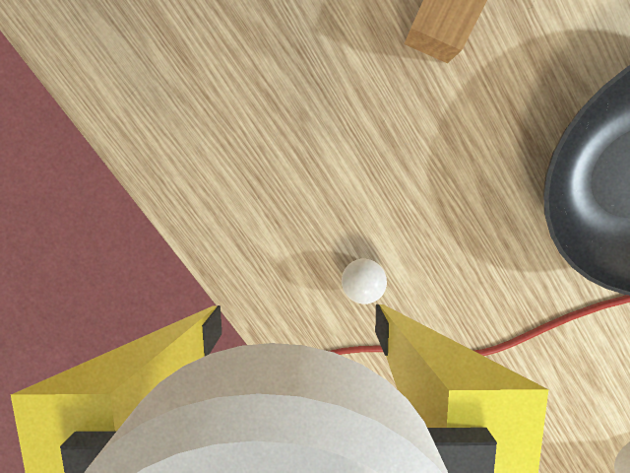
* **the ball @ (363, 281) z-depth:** 258mm.
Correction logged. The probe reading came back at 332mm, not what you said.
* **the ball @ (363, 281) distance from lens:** 332mm.
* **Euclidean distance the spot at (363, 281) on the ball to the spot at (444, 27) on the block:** 240mm.
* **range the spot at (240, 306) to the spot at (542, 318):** 373mm.
